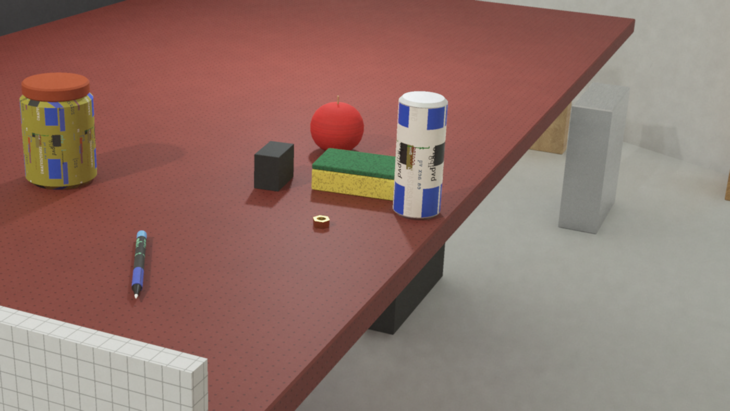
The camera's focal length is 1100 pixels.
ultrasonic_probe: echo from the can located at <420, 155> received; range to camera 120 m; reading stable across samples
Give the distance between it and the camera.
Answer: It looks closer to 117.5 cm, so I'd double-check that 120 m.
